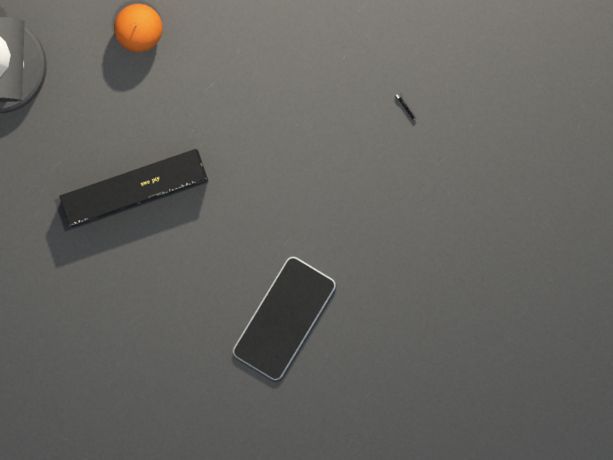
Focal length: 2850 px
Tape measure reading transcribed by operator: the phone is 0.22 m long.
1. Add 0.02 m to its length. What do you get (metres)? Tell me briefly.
That would be 0.24 m.
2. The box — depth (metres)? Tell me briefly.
The camera sees the box at a depth of 5.37 m.
